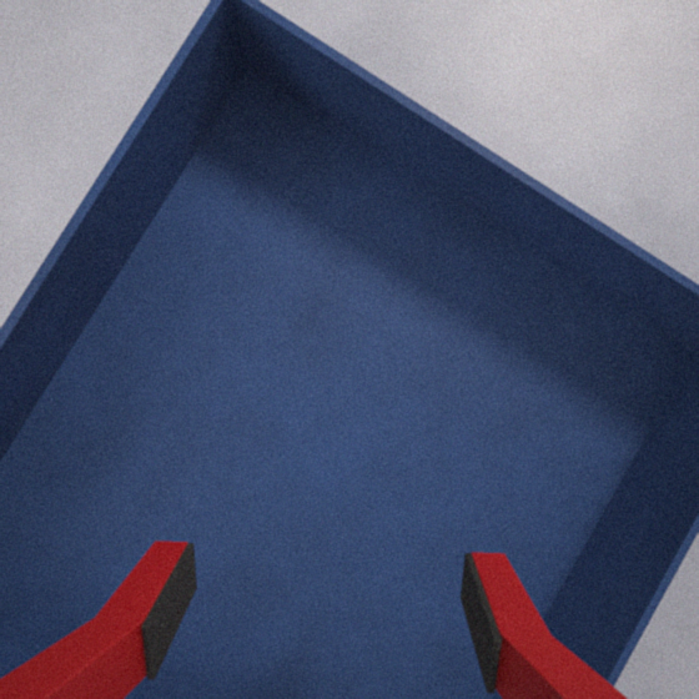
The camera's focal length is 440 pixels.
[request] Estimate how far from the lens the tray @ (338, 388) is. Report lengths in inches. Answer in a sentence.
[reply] The camera is separated from the tray @ (338, 388) by 8 inches.
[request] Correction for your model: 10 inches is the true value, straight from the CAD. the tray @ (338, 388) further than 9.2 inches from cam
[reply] yes
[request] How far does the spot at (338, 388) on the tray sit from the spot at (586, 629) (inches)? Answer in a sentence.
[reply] The Euclidean distance from the spot at (338, 388) on the tray to the spot at (586, 629) measures 7.2 inches.
